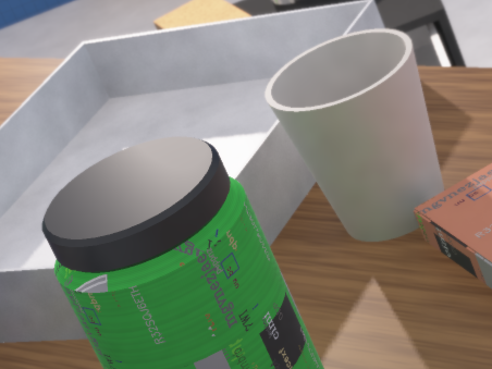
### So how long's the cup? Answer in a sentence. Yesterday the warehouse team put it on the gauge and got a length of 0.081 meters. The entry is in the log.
The answer is 0.081 meters.

